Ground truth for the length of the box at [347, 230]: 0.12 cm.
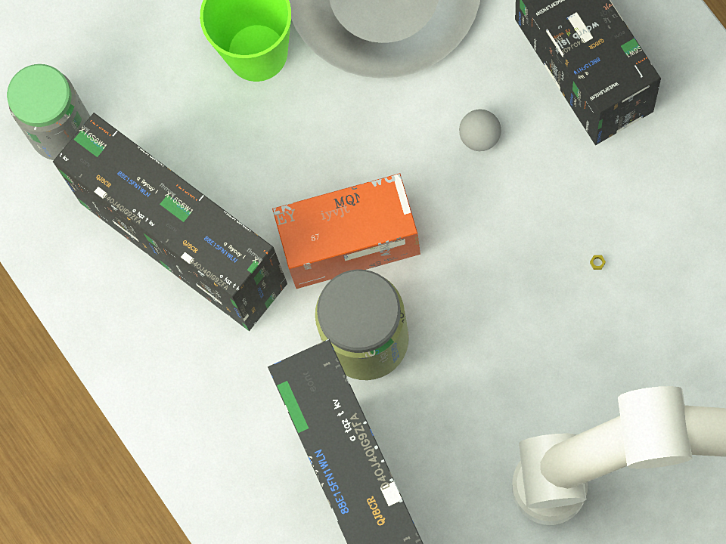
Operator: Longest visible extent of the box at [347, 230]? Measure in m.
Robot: It looks closer to 0.12 meters, so I'd double-check that 0.12 cm.
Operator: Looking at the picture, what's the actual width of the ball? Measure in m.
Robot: Approx. 0.04 meters
